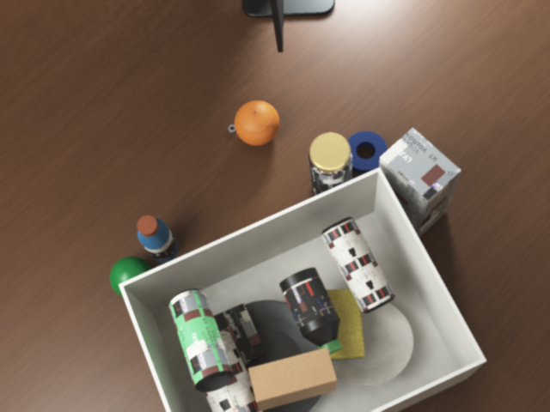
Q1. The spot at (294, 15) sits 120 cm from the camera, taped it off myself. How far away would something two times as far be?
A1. 240 cm

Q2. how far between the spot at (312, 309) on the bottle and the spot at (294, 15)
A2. about 52 cm

